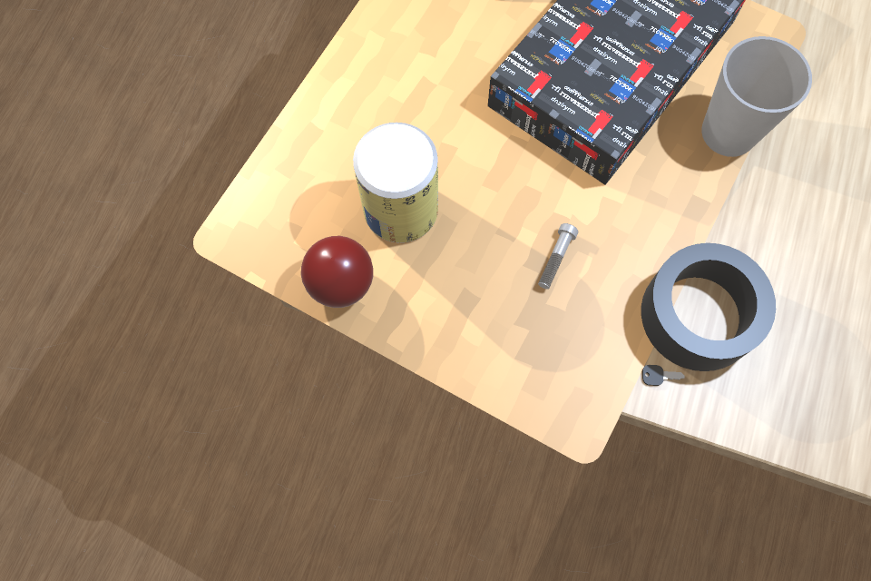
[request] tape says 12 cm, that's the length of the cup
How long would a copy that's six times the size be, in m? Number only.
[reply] 0.72
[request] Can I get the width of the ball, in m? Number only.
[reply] 0.066
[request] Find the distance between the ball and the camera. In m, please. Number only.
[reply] 0.749
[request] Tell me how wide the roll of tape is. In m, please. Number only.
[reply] 0.12
